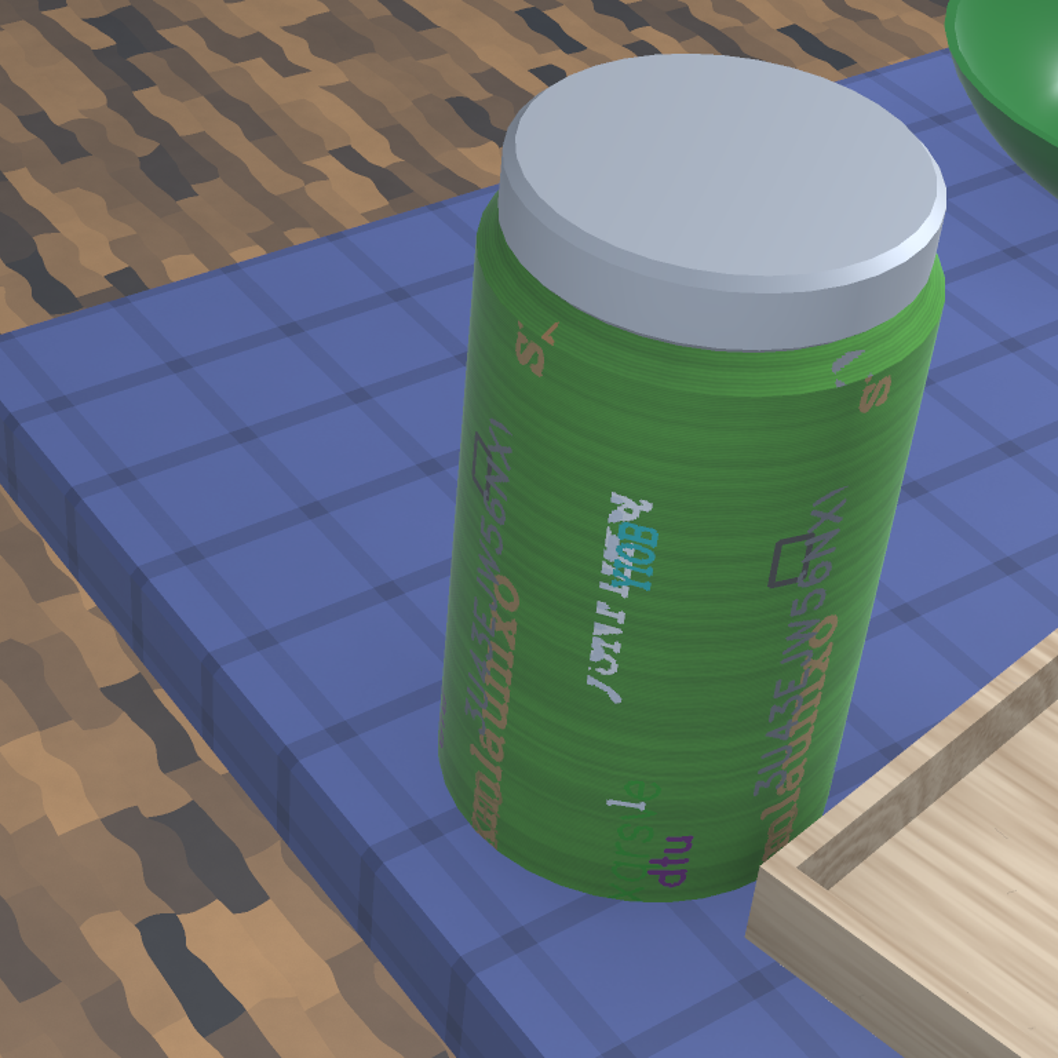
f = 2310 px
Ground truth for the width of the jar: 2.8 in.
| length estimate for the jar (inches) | 5.7 |
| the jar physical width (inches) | 2.8 |
